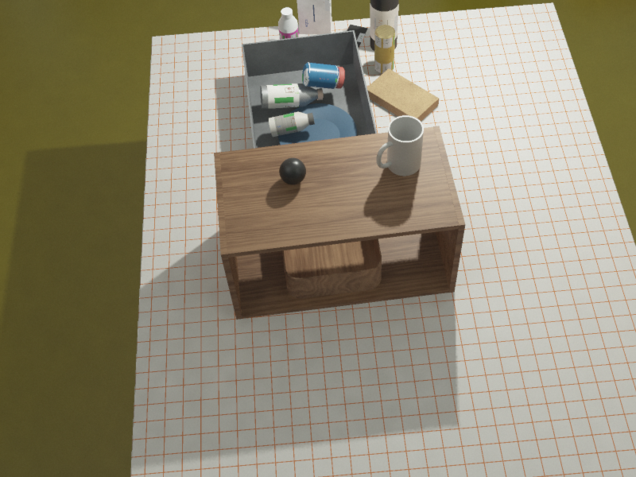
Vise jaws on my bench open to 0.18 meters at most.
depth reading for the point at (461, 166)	2.2 meters
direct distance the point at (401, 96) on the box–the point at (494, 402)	0.87 meters
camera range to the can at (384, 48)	2.32 meters
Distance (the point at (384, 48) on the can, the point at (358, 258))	0.62 meters
